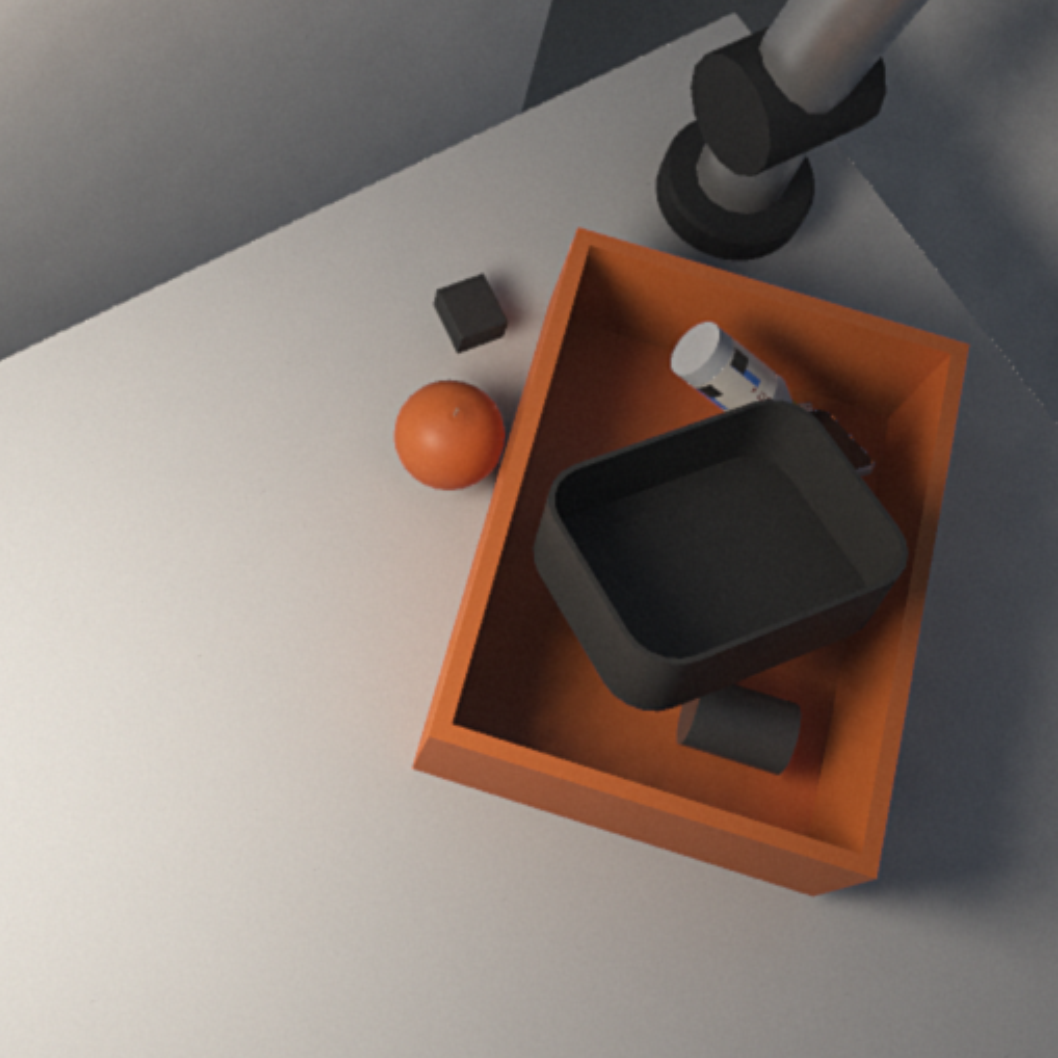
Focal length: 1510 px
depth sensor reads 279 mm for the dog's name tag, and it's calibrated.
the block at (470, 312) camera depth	1196 mm
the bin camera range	1063 mm
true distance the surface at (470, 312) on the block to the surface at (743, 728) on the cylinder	381 mm
